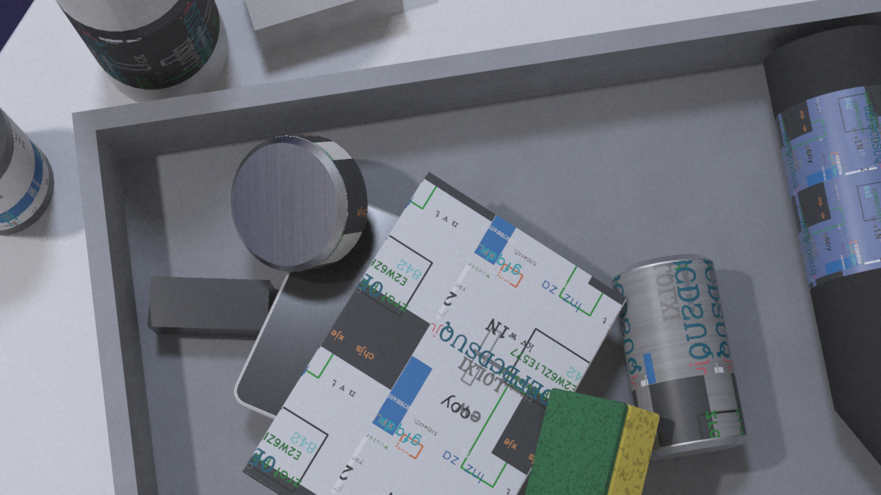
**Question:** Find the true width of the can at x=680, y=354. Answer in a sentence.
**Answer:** For the can at x=680, y=354, the width is 6.5 cm.

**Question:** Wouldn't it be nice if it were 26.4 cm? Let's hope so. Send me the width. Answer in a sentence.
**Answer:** The span of the can at x=680, y=354 from edge to edge is 6.5 cm.

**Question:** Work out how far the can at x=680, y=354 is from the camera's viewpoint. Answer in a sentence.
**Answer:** The camera is separated from the can at x=680, y=354 by 100 cm.

